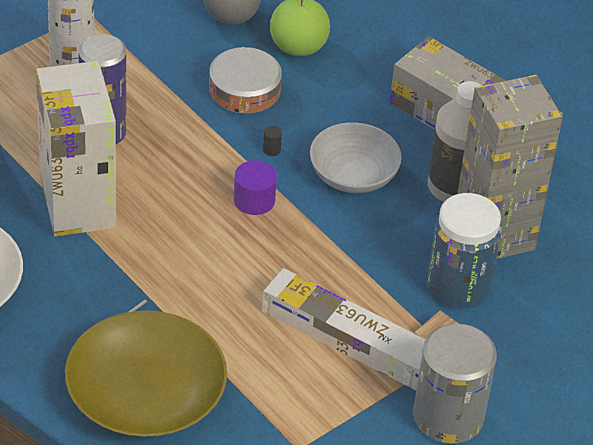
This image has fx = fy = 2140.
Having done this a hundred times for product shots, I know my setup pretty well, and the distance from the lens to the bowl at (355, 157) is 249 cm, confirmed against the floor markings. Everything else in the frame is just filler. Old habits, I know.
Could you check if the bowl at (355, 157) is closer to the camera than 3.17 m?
Yes
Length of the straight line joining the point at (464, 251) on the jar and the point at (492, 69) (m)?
0.41 m
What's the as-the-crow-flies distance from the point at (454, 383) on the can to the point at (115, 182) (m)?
0.46 m
